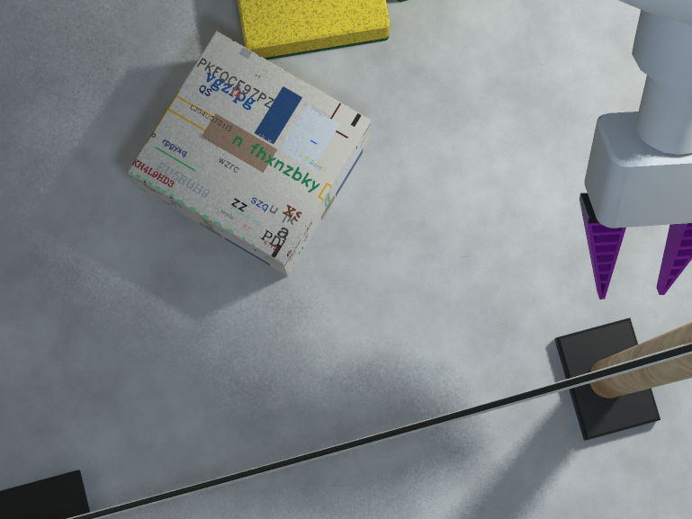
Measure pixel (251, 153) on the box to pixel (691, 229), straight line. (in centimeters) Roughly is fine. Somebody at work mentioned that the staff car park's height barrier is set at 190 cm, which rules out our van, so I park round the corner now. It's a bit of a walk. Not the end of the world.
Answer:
33 cm
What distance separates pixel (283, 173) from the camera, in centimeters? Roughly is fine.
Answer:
107 cm
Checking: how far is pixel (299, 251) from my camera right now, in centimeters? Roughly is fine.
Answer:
110 cm
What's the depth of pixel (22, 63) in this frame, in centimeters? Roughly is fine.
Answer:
115 cm
